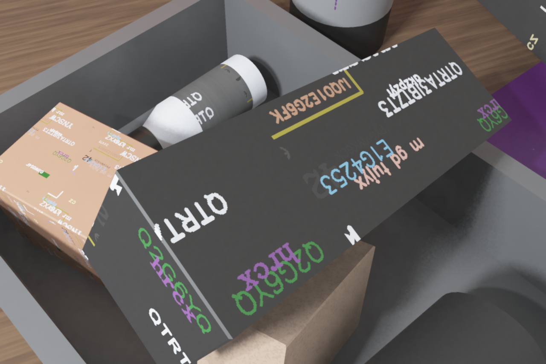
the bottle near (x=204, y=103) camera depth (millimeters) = 384
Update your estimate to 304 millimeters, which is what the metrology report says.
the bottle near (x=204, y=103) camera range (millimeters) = 304
